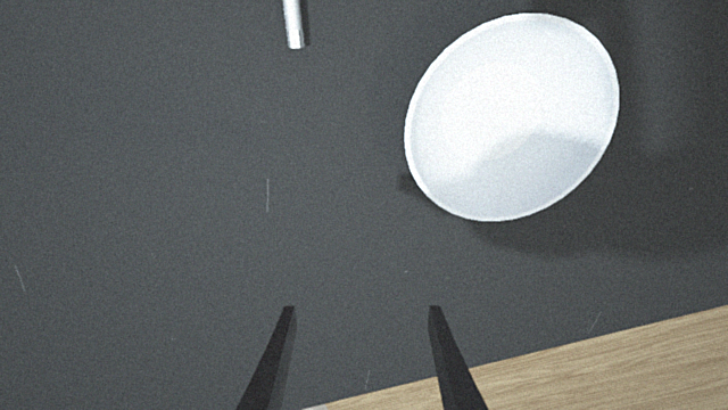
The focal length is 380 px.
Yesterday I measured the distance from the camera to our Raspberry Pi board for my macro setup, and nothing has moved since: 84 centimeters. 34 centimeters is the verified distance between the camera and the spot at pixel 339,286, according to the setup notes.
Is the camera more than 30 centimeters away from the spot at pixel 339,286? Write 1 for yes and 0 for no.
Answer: 1
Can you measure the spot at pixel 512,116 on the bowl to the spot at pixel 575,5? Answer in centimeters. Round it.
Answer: 7 centimeters
